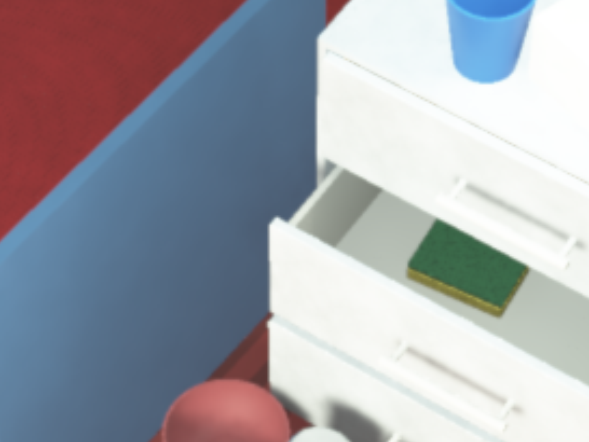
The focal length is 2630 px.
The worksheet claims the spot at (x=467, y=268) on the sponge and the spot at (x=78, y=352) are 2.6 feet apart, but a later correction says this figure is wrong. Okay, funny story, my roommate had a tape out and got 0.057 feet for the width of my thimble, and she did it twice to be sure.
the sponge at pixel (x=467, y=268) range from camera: 9.1 feet.
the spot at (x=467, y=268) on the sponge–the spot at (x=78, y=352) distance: 1.9 feet.
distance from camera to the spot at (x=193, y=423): 9.5 feet.
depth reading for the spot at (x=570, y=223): 8.3 feet.
